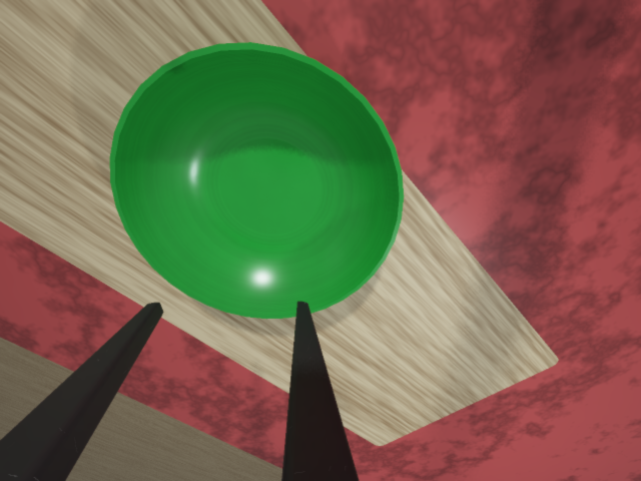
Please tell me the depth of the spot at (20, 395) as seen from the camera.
1411mm

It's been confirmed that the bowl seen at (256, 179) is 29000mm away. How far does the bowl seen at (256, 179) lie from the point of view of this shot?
29000mm can't be right. It looks like about 227mm.

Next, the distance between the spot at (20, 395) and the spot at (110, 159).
1997mm

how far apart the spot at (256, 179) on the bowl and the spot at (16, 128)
177mm

